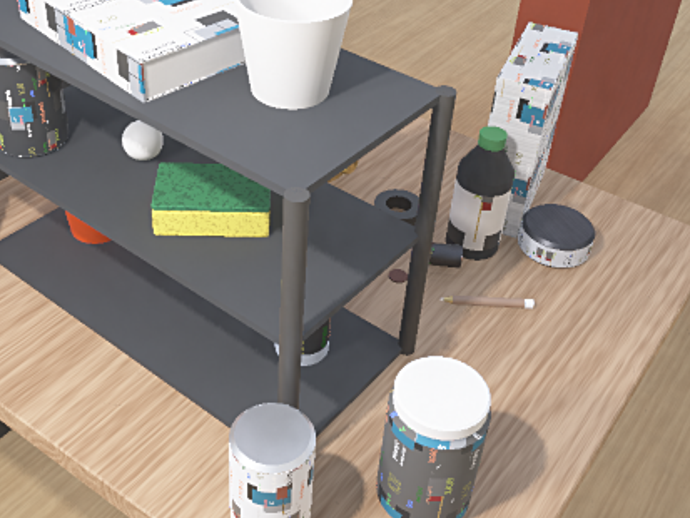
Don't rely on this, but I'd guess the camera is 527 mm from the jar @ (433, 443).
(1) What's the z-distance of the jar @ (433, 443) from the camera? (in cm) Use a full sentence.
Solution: Measured from the camera, the jar @ (433, 443) is 69.6 cm away.
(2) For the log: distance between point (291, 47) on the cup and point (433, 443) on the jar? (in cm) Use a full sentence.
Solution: The 3D distance between point (291, 47) on the cup and point (433, 443) on the jar comes to 31.7 cm.
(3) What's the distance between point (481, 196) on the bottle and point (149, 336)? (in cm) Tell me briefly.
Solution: Straight-line distance, point (481, 196) on the bottle to point (149, 336): 38.6 cm.
